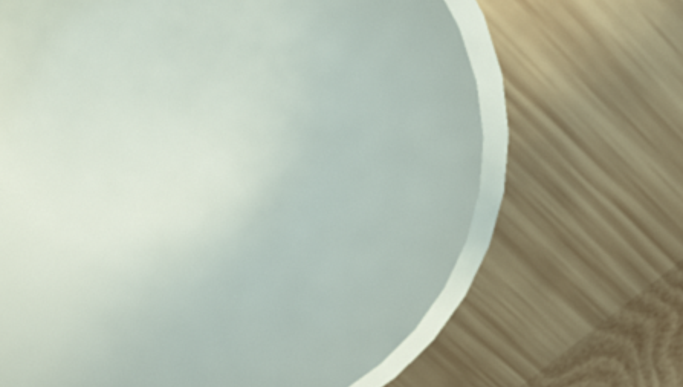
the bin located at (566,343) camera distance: 163 millimeters
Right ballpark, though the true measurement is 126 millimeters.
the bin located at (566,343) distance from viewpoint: 126 millimeters
